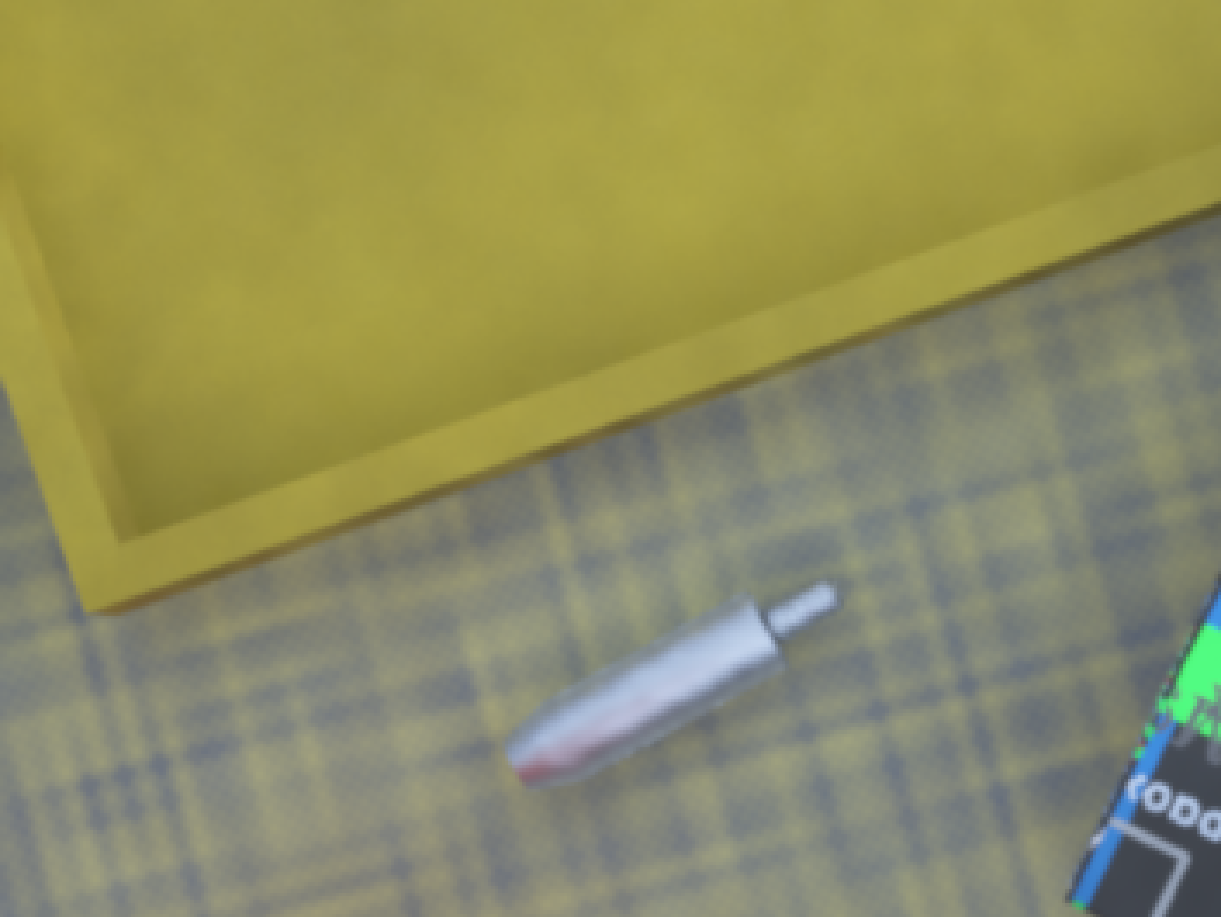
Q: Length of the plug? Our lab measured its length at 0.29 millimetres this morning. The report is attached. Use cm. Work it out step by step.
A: 0.29 millimetres can't be right, so I'll go by the picture.
Distance from the camera: about 60.1 cm
Endpoints: (514, 768), (838, 589)
Apparent size = sqrt((838 - 514)^2 + (768 - 589)^2) = 370 px
Focal length: about 4430 px
Actual size = distance from the camera * apparent size / focal length = 60.1 * 370 / 4430 = 5.0 cm
